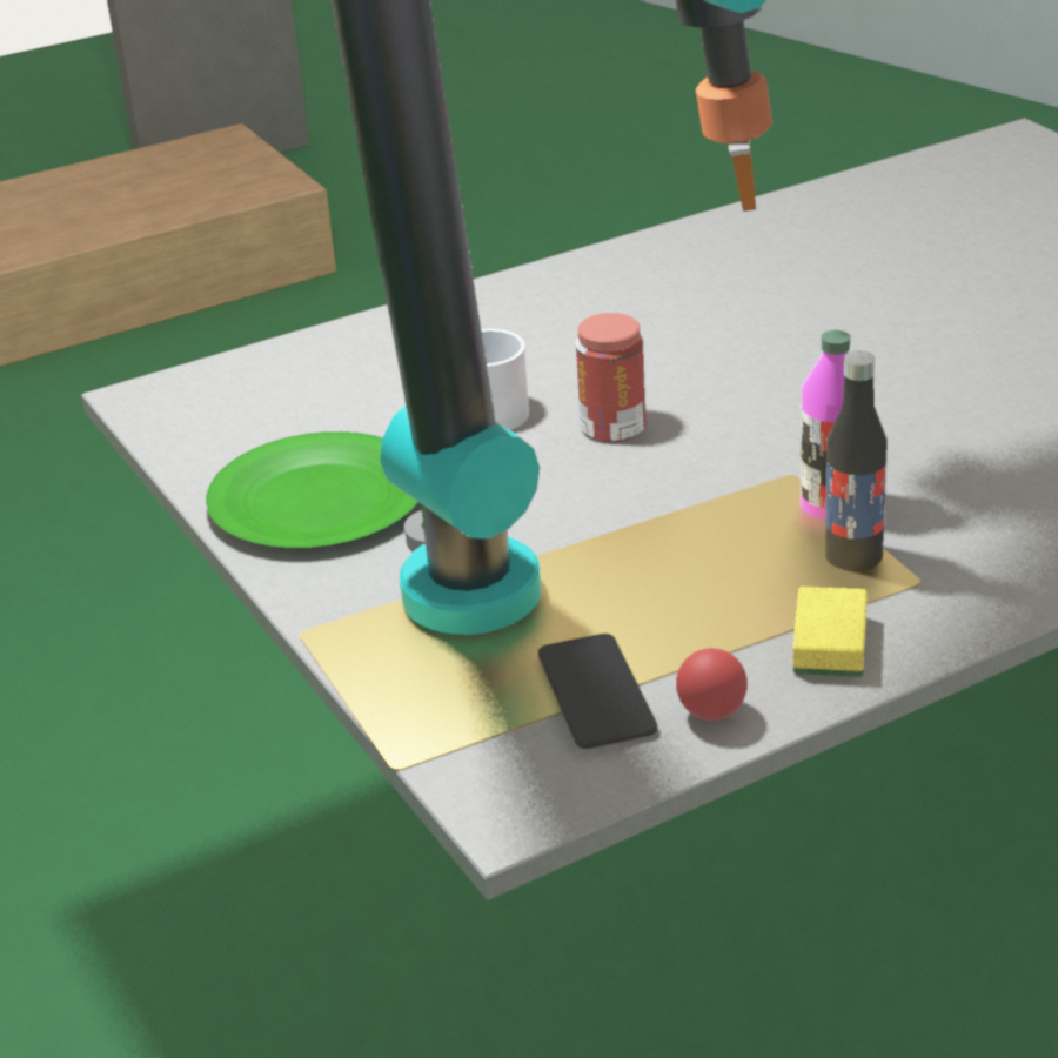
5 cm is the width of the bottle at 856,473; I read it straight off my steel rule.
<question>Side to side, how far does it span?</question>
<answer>5 cm</answer>
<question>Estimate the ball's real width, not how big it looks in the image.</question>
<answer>6 cm</answer>
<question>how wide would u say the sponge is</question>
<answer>6 cm</answer>
